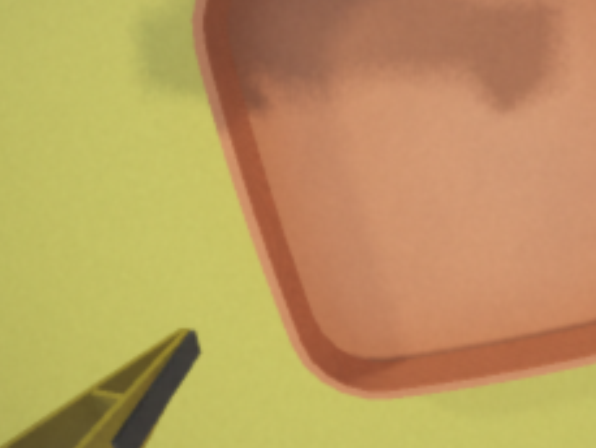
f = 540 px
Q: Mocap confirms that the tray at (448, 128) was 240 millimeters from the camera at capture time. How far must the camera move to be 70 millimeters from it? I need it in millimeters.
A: That comes to 170 millimeters.
